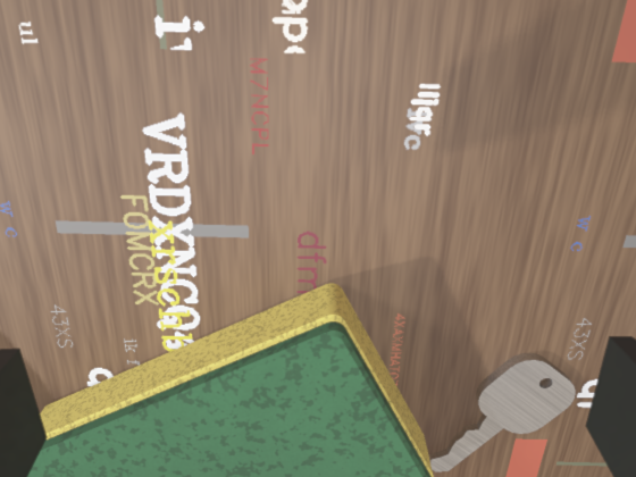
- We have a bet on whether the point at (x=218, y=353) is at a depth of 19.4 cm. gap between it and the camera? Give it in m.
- 0.149 metres
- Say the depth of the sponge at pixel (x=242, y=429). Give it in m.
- 0.145 metres
